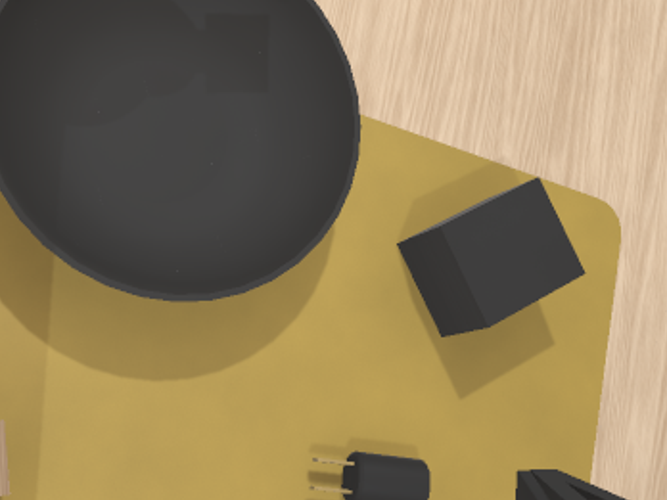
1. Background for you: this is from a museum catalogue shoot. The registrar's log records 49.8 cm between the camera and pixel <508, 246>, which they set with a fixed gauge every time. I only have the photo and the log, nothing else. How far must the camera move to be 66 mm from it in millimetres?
432
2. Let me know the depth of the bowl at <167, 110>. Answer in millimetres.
486
